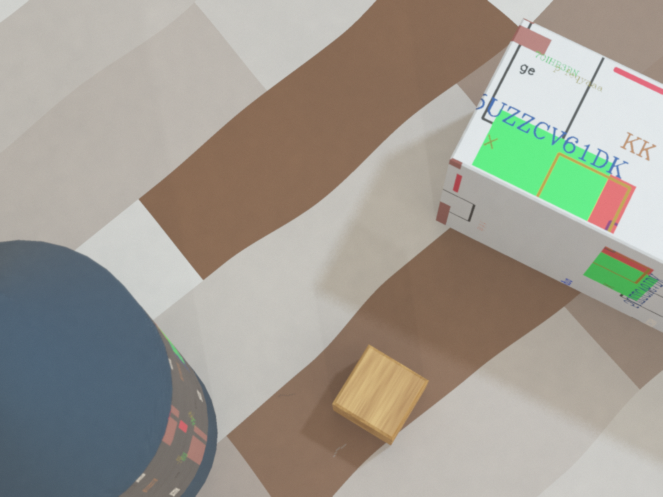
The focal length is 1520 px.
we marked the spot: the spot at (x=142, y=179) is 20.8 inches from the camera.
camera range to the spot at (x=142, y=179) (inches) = 20.8
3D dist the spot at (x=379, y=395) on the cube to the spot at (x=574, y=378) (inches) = 2.8
